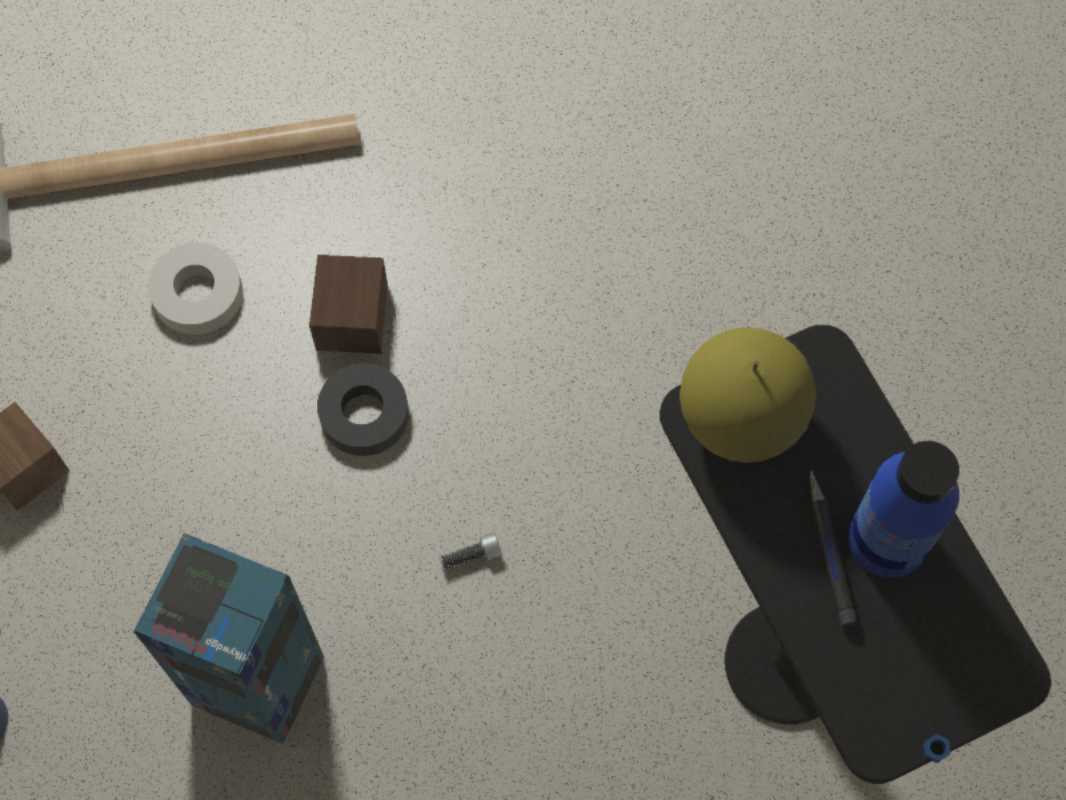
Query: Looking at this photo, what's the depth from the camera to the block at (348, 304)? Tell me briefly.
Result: Approximately 52.9in.
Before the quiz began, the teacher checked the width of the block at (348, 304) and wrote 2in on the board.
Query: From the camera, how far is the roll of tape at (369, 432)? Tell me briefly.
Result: Depth: 49.1in.
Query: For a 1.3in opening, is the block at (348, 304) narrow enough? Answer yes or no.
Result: no
